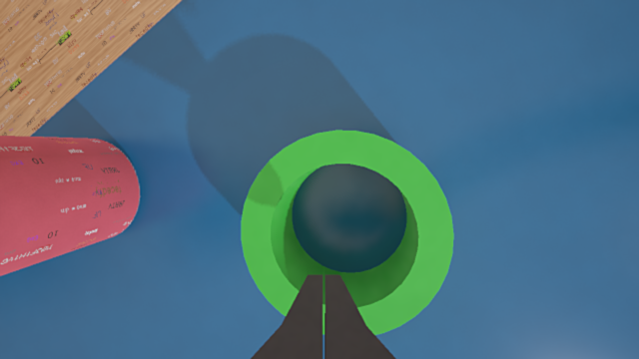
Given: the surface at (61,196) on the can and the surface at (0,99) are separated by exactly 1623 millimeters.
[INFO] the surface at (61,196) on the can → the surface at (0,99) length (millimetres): 1623
